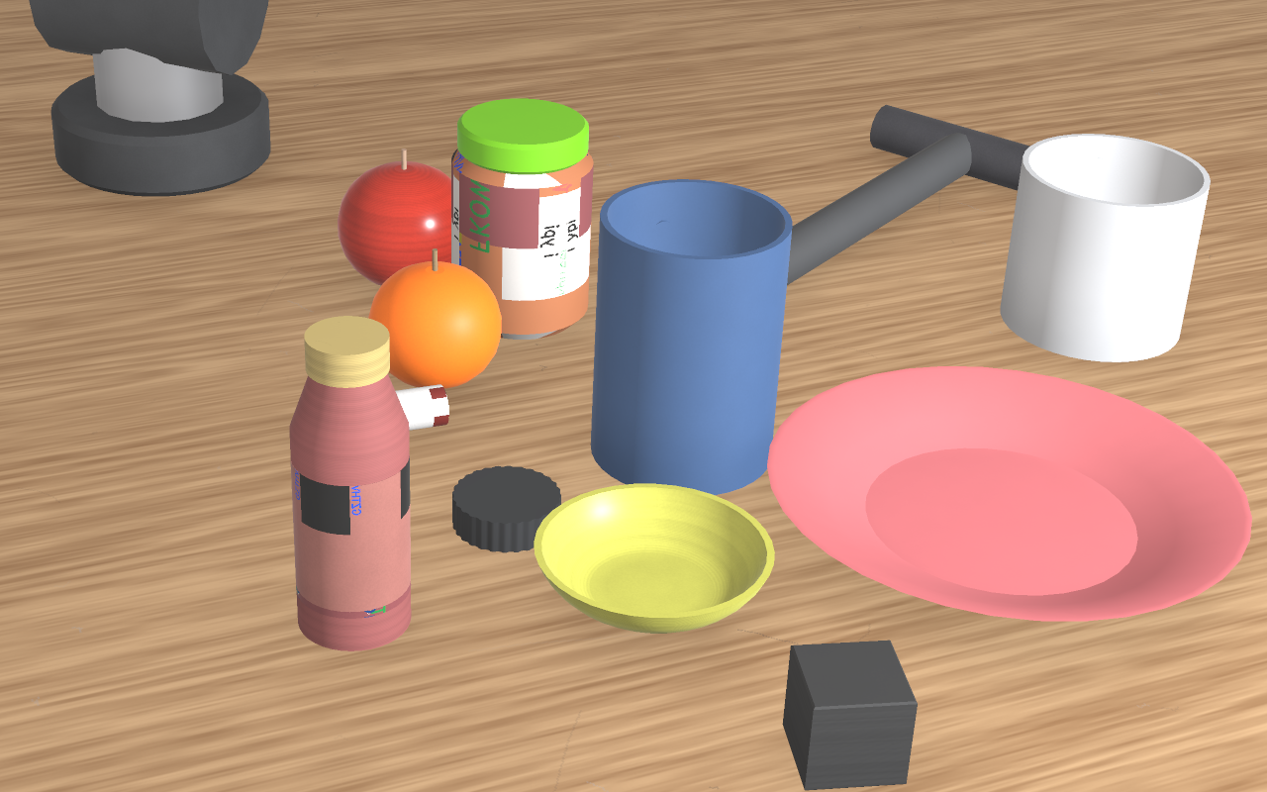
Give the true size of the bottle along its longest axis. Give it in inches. approximately 5 inches
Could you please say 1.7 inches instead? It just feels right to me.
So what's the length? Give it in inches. approximately 5 inches
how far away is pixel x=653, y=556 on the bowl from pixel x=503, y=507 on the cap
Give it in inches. approximately 2.5 inches
